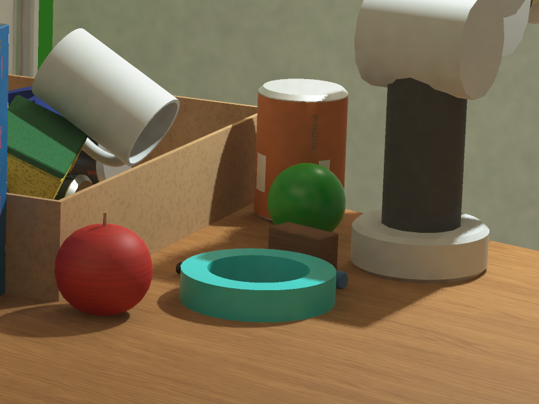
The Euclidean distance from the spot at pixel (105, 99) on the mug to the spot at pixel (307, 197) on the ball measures 0.6 ft.
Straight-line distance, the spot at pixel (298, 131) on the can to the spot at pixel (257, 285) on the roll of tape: 0.9 ft.
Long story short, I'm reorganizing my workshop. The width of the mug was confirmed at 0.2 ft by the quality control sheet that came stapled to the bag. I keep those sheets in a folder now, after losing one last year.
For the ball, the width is 0.2 ft.
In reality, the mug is 0.2 ft wide.
